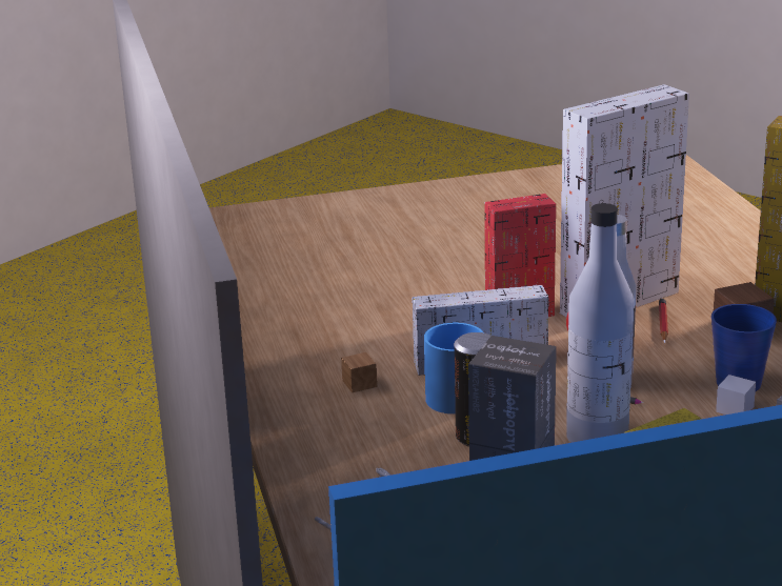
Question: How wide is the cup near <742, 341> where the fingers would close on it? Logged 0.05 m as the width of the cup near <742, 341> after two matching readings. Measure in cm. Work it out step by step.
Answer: True span = 5.0 cm (from the question)
No estimate is needed, so the answer is 5.0 cm.
